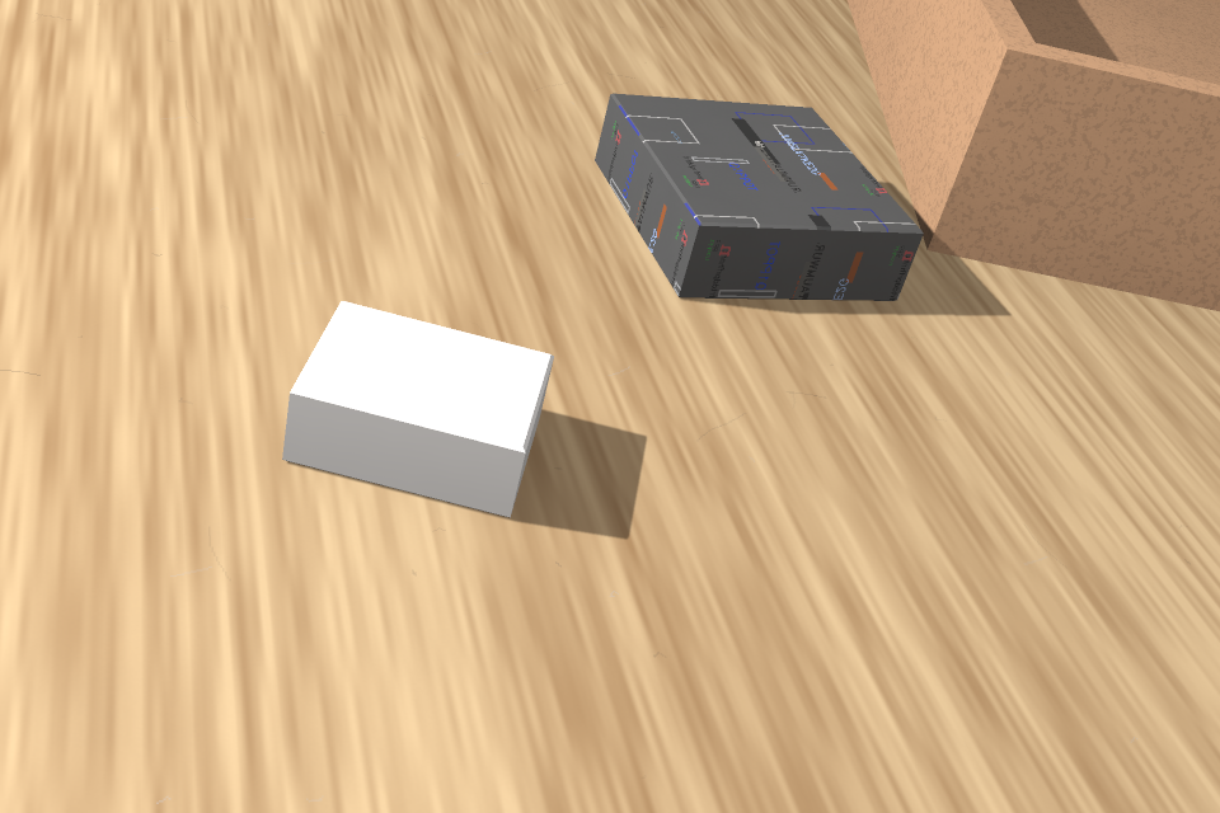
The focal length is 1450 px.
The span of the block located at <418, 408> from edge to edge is 5.5 centimetres.
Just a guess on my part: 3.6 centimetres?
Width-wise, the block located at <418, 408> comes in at 5.5 centimetres.
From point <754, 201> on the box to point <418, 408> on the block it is 15.6 centimetres.
